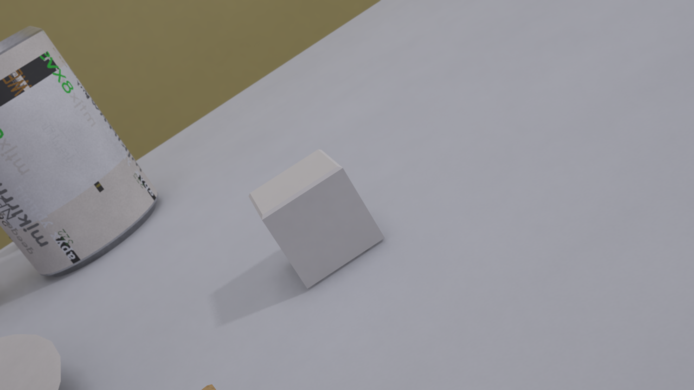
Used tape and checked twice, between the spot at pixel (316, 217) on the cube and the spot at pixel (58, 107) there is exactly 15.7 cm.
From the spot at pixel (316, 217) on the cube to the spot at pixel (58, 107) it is 15.7 cm.
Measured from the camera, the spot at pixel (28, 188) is 29.5 cm away.
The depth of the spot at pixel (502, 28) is 29.4 cm.
